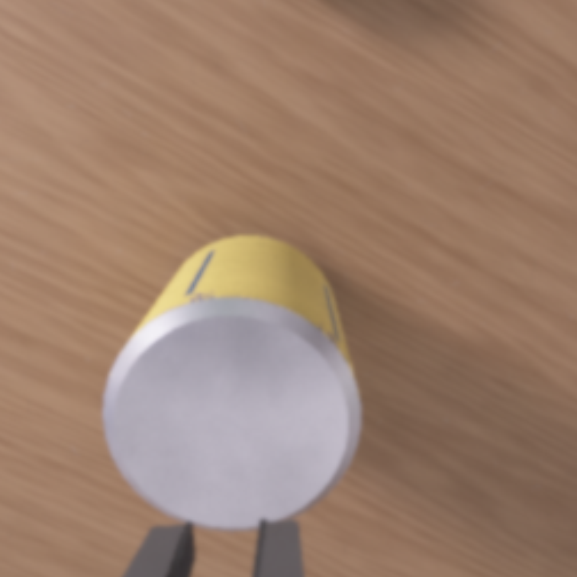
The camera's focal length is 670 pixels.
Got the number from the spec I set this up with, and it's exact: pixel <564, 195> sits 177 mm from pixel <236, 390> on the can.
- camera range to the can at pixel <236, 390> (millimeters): 187
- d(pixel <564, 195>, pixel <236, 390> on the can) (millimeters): 177
